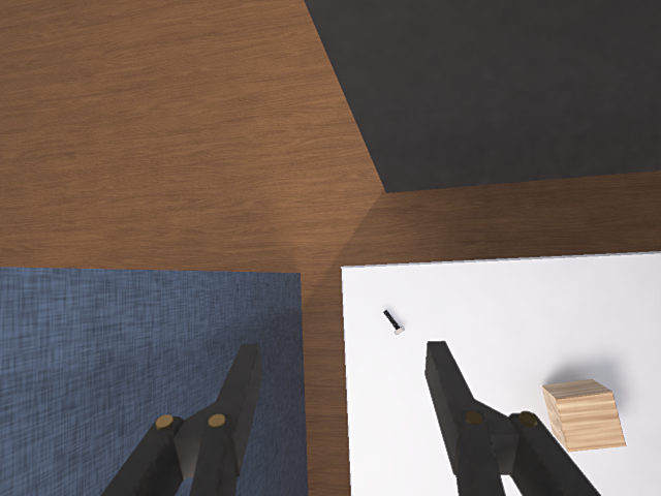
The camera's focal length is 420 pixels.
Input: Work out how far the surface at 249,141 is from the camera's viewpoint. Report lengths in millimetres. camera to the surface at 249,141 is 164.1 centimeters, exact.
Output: 1641
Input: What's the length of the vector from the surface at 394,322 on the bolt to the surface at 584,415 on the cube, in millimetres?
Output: 202
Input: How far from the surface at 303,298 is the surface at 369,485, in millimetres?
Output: 1082
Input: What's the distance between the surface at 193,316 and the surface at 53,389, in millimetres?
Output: 325
